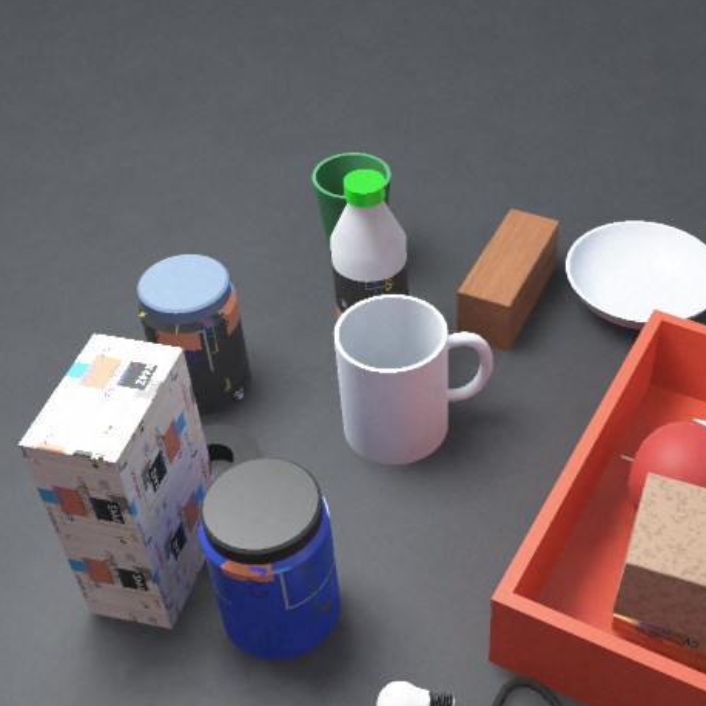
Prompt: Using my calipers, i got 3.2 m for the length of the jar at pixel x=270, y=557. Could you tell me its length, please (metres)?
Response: About 0.136 m, going by the photo. Is 3.2 m a typo?

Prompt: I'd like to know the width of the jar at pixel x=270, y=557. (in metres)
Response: about 0.075 m

